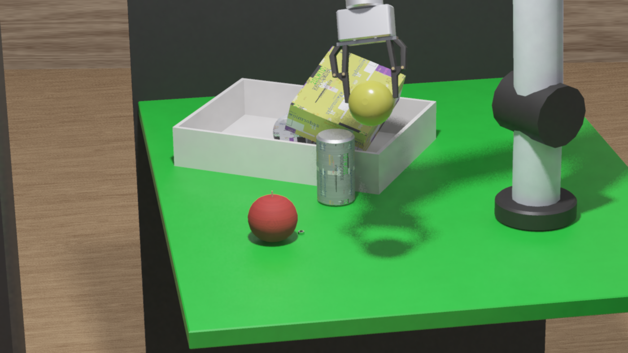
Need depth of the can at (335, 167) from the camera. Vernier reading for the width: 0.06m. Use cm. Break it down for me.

Actual size = 6.0 cm (from the question)
Edge pixels: (317, 167), (354, 167)
Size in pixels = 354 - 317 = 37 px
Focal length ~ 1920 px
Depth = focal length * actual size / size in pixels = 1920 * 6.0 / 37 = 311.4 cm
